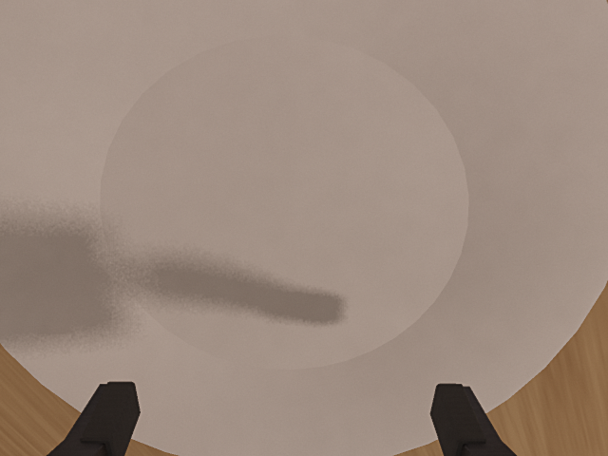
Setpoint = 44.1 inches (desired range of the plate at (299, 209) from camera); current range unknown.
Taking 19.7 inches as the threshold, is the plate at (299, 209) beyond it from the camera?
no
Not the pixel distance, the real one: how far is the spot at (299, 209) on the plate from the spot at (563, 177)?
3.3 inches
